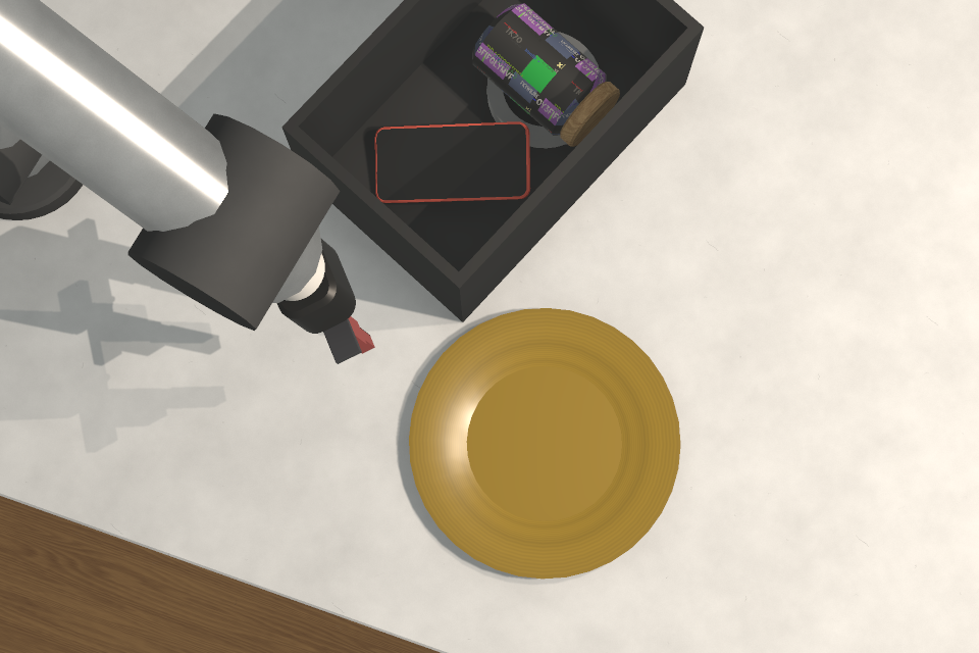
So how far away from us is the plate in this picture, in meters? 1.8 m
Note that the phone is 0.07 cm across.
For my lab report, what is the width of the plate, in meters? 0.24 m
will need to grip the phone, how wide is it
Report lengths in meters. About 0.07 m, going by the photo. Is 0.07 cm a typo?
